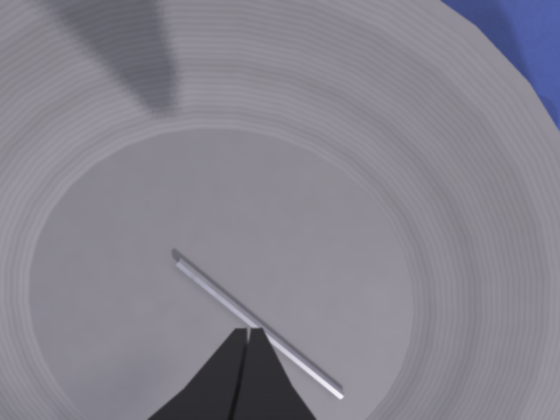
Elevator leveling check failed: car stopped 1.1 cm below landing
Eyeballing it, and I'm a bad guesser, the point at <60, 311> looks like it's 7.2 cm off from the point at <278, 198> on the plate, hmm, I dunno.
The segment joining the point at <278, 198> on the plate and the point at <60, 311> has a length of 8.6 cm.
